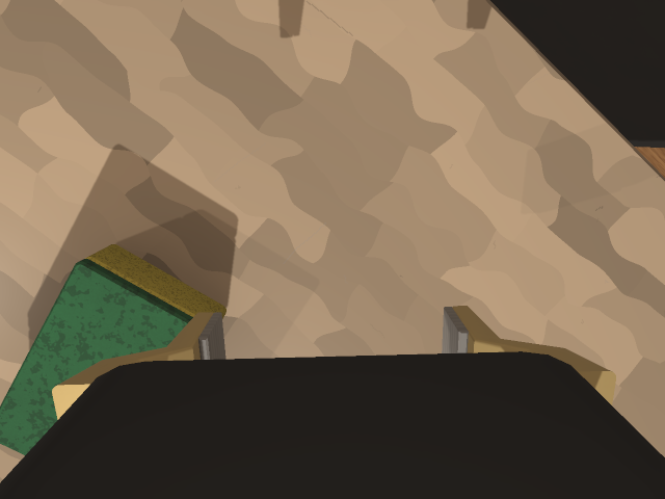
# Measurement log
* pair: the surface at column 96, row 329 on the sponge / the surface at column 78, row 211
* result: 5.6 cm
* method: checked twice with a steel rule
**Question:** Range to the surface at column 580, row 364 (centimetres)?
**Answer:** 9.5 cm from the camera.

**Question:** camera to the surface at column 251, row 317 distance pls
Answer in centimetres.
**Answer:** 21.8 cm from the camera.

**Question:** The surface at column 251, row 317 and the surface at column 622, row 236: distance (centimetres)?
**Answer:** Straight line: 17.8 cm.

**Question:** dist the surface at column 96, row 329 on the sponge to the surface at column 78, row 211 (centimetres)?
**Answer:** It's 5.6 cm.

